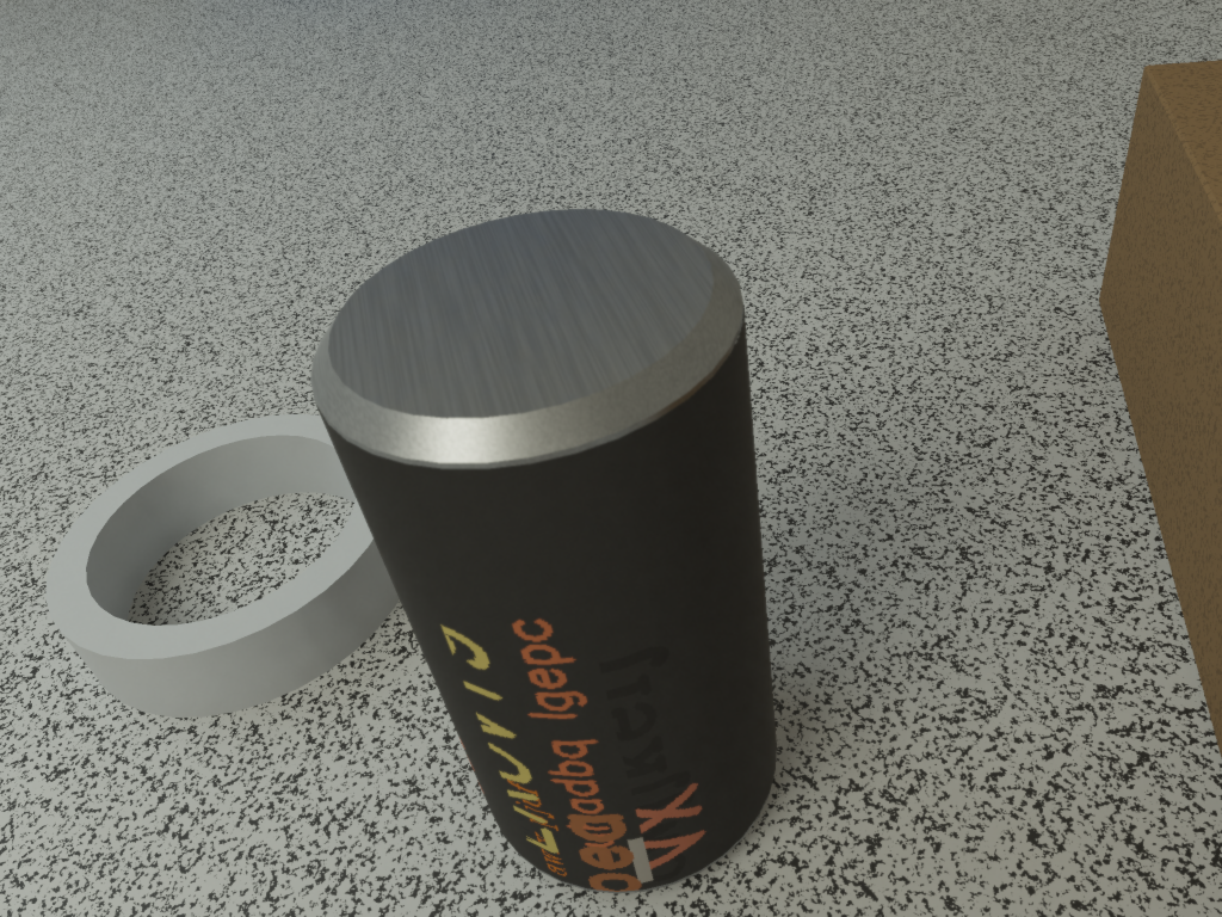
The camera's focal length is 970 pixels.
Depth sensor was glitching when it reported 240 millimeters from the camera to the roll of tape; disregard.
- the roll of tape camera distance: 237 millimeters
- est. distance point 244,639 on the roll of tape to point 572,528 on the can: 141 millimeters
